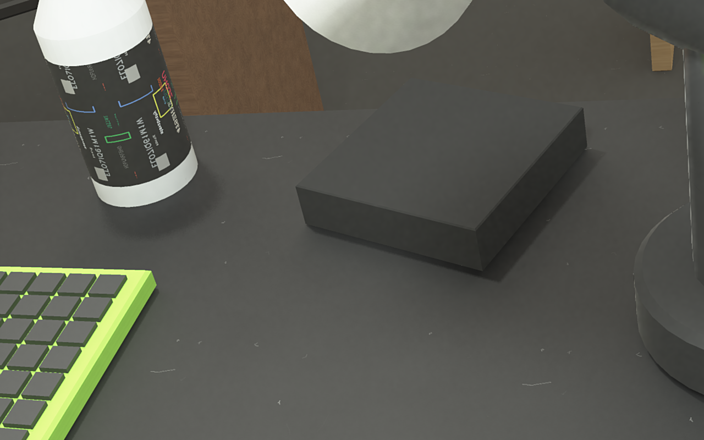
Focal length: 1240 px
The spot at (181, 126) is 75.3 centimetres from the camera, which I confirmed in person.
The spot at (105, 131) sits 72.3 centimetres from the camera.
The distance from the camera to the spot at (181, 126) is 75.3 centimetres.
